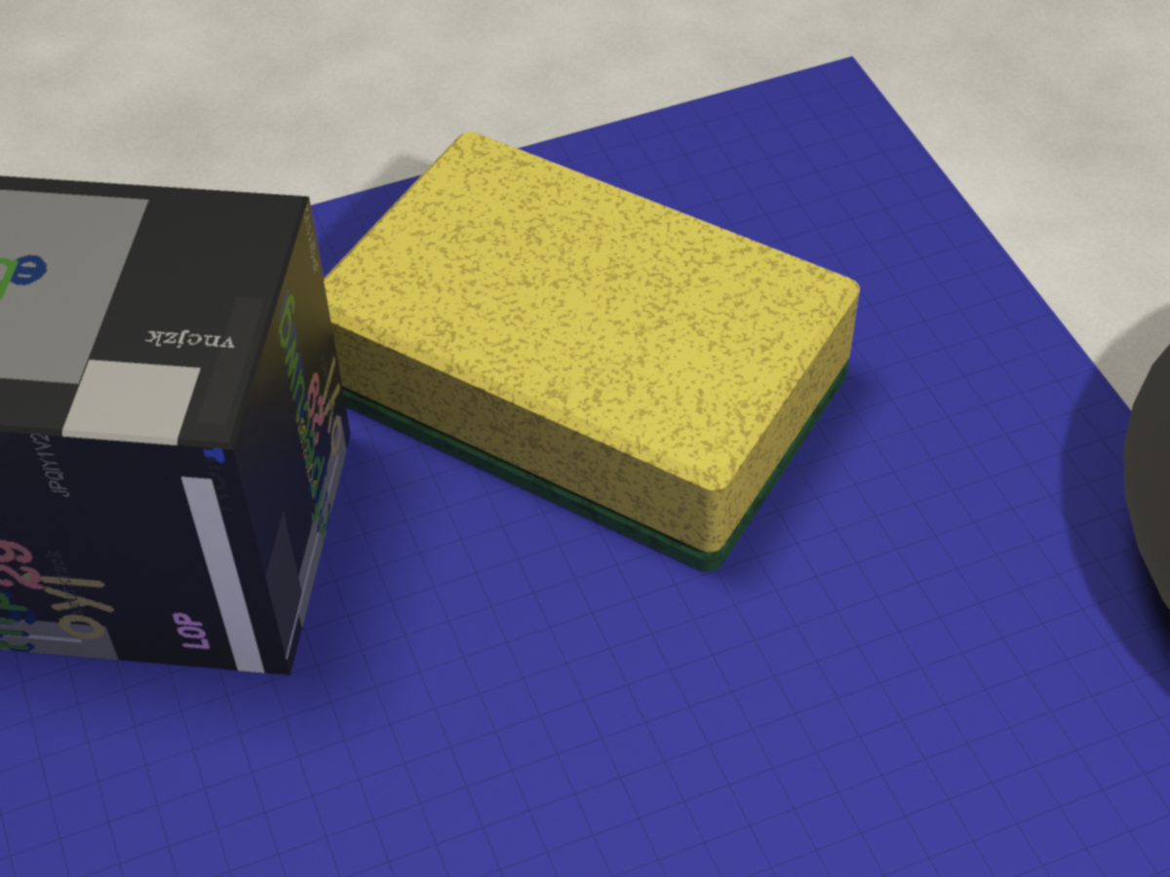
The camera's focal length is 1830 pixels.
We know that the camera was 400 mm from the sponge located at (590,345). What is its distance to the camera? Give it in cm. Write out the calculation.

Depth = 40.0 cm, as given
There's nothing to calculate: the depth is 40.0 cm.
